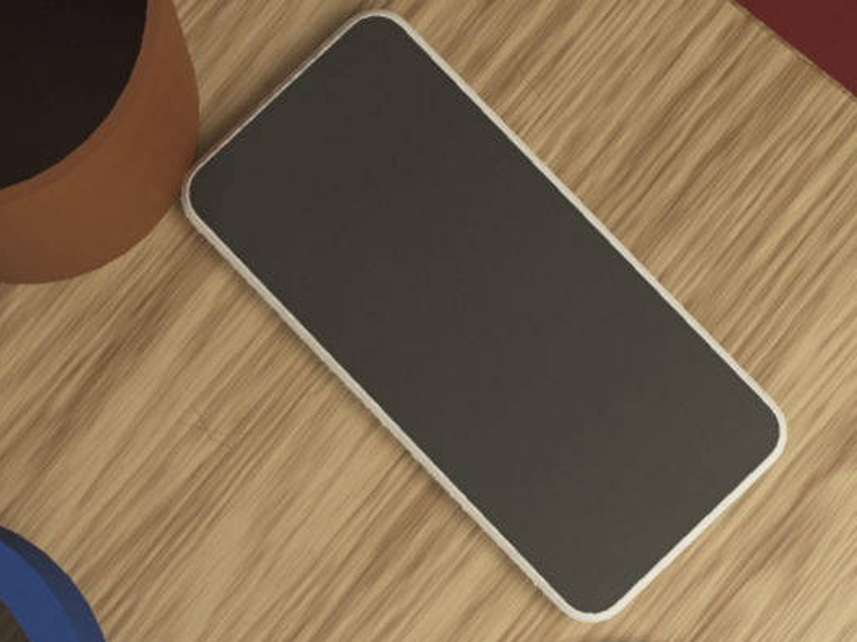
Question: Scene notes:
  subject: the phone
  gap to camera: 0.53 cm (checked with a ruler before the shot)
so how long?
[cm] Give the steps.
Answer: 0.53 cm can't be right, so I'll go by the picture.
Depth ≈ 52.6 cm
Edges: (271, 94), (696, 536)
Size in the image = √((696 − 271)² + (536 − 94)²) = 613 px
Focal length ≈ 2140 px
True size = depth × size in the image / focal length = 52.6 × 613 / 2140 = 15.1 cm
